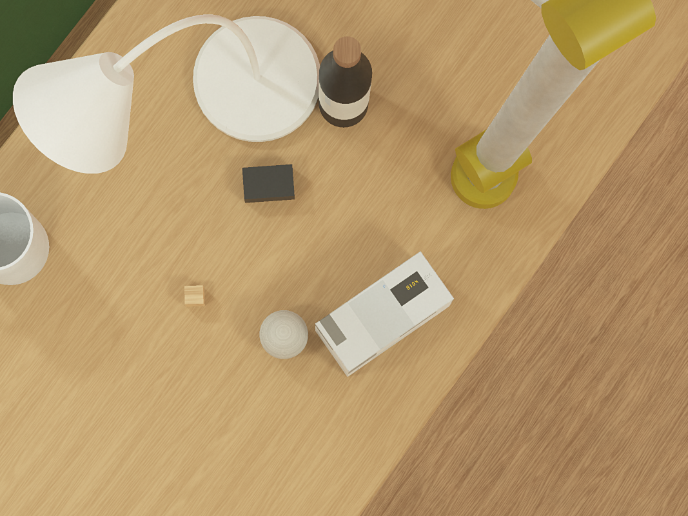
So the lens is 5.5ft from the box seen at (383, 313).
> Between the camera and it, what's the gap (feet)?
5.5
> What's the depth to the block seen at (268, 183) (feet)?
5.7
